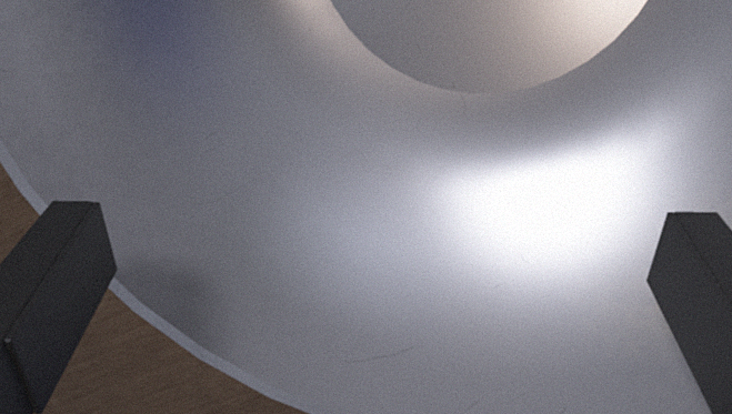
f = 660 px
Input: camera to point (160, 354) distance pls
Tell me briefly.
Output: About 1243 millimeters from the camera.
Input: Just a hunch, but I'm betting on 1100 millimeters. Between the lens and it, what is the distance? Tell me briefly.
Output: 1243 millimeters, roughly.
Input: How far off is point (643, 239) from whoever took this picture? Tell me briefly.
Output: It's roughly 130 millimeters from the lens.
